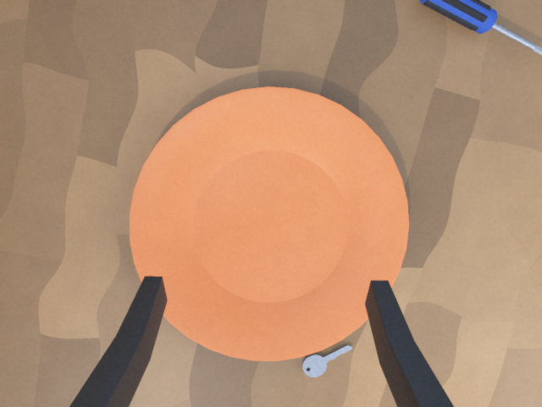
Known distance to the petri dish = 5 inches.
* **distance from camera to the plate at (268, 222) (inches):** 13
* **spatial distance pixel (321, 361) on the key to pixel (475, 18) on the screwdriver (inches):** 13
